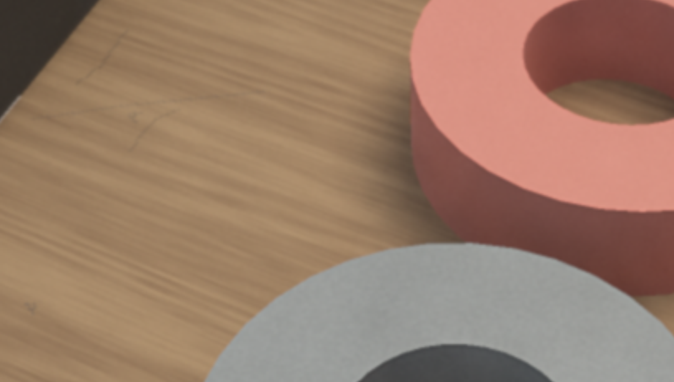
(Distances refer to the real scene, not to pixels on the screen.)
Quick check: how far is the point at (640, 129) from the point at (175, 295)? 7.5 centimetres.
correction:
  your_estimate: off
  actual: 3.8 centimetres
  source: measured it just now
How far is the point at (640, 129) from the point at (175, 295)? 3.8 centimetres.
